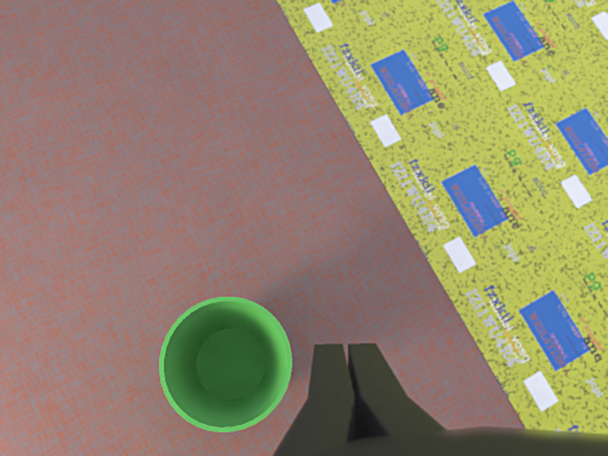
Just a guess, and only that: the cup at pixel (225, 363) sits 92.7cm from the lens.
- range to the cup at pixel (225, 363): 44cm
